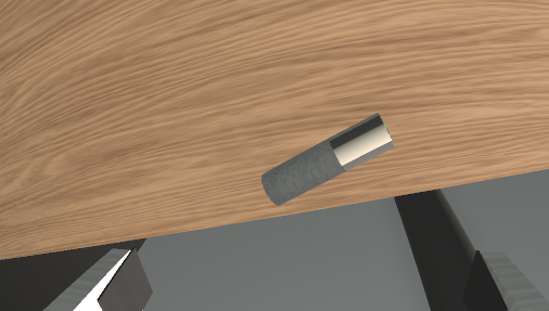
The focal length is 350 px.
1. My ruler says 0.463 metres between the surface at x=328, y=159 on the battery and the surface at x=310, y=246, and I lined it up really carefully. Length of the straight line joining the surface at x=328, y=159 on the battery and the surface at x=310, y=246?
0.463 metres
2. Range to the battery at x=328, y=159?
0.167 metres
